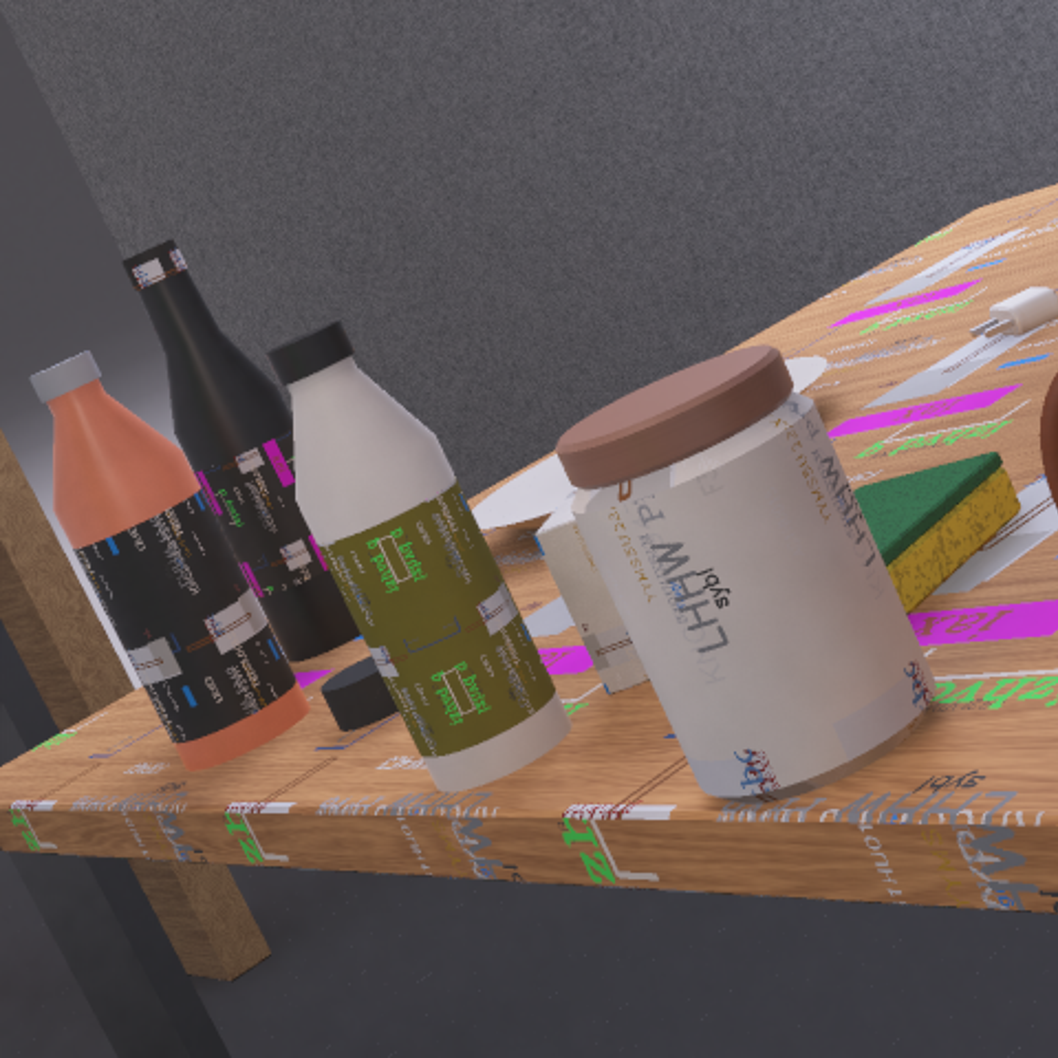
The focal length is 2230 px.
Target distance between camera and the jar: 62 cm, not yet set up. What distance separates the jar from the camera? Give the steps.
True size ≈ 13.1 cm
Opposite edges: (659, 382), (836, 781)
Size in the image = sqrt((836 - 659)^2 + (781 - 382)^2) = 436 px
Depth = focal length * true size / size in the image = 2230 * 13.1 / 436 = 67.0 cm
